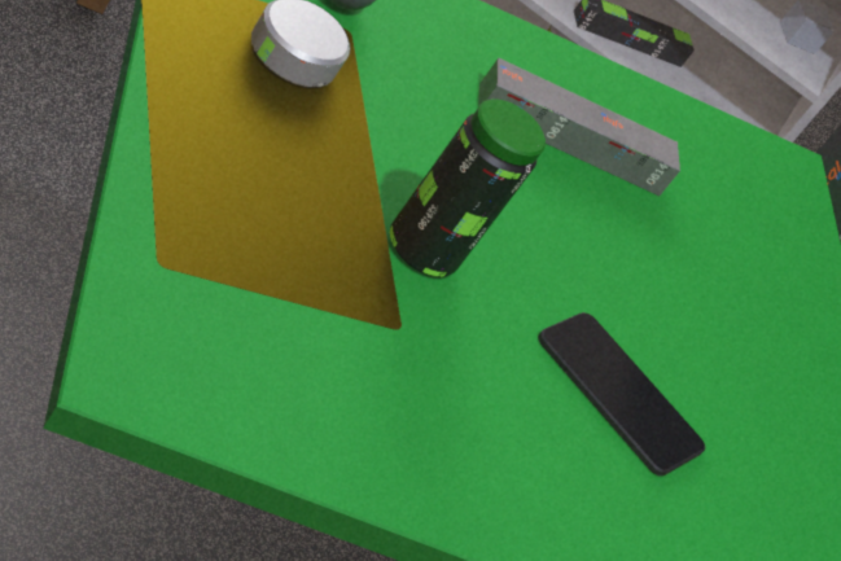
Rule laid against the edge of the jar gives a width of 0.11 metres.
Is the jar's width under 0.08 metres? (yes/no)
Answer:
No
